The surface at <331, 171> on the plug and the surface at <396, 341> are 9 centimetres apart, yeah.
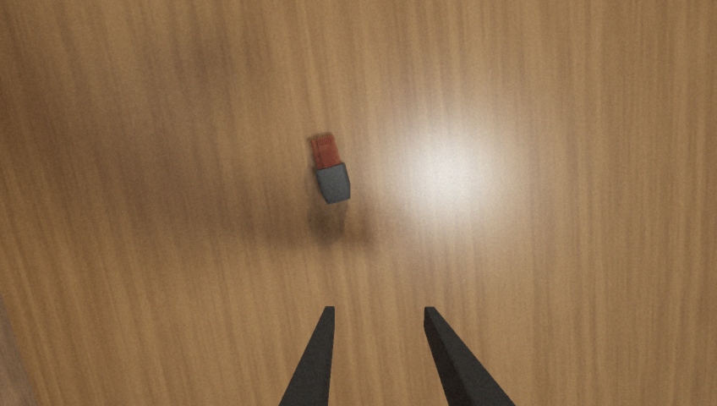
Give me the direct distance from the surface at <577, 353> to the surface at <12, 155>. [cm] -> about 28 centimetres
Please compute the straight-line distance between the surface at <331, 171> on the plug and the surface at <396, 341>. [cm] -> 9 centimetres
